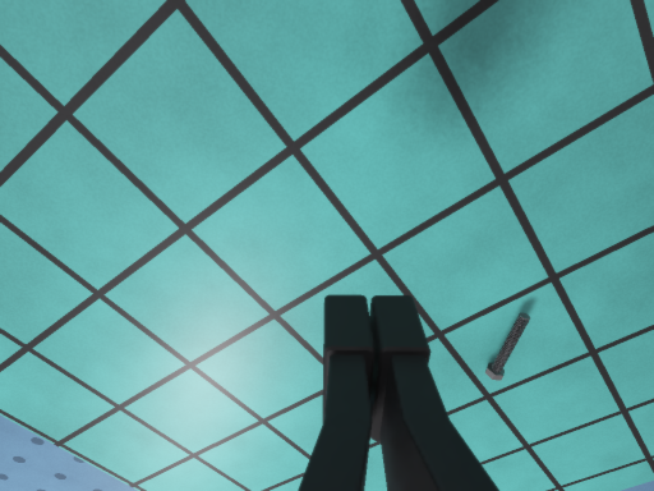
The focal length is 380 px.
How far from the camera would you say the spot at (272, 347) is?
5.8 inches
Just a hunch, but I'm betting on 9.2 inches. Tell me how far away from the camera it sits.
5.8 inches
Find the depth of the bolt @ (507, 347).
5.6 inches
